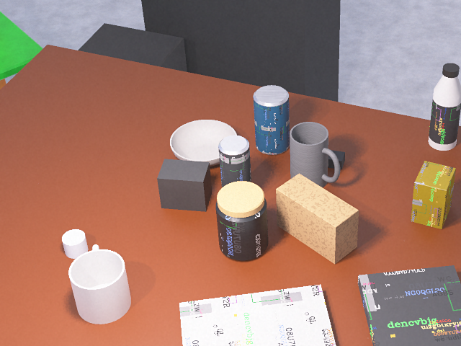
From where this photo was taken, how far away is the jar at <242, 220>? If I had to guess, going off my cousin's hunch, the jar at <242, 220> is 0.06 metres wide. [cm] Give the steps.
True size ≈ 8.1 cm
Endpoints: (217, 221), (266, 219)
Size in the image = sqrt((266 - 217)^2 + (221 - 219)^2) = 49 px
Focal length ≈ 900 px
Distance from the camera = focal length * true size / size in the image = 900 * 8.1 / 49 = 148.8 cm
